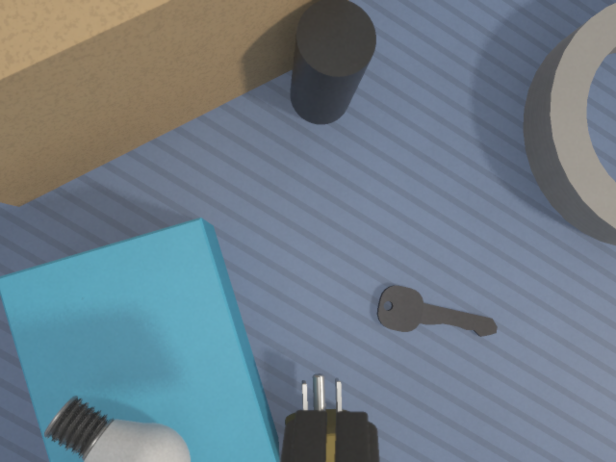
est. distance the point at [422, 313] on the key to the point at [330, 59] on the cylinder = 11.2 centimetres
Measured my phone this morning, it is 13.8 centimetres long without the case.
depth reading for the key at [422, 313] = 22.7 centimetres
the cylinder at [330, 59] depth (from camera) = 17.3 centimetres
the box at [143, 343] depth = 18.2 centimetres
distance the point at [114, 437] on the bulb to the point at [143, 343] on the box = 3.1 centimetres
